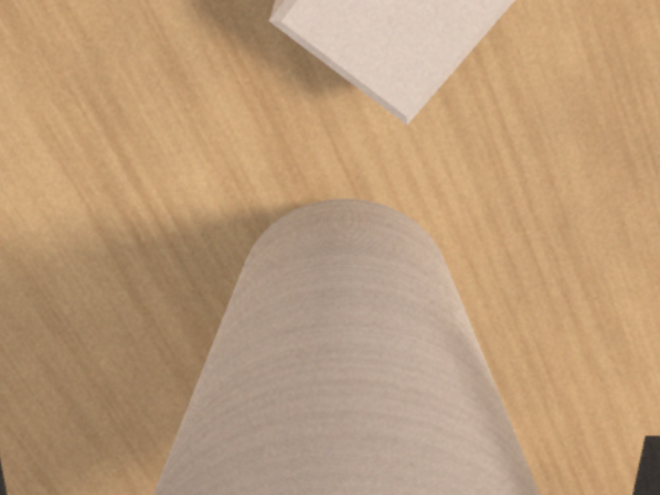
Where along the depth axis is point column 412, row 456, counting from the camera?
It's about 109 mm away.
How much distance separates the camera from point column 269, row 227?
It's roughly 192 mm from the lens.
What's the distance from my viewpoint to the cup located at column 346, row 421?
The camera is 114 mm from the cup located at column 346, row 421.
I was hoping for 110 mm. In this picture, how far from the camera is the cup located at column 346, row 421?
Approximately 114 mm.
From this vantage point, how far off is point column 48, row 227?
Approximately 193 mm.
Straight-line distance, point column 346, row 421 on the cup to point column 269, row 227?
Close to 84 mm.
